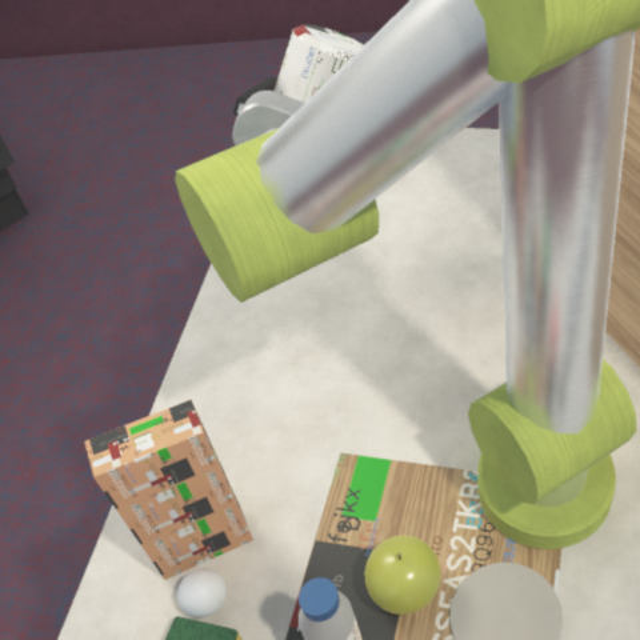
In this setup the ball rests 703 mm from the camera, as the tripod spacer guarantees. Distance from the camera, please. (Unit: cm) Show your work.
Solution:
Depth = 70.3 cm (your figure)
There's nothing to calculate: the depth is 70.3 cm.
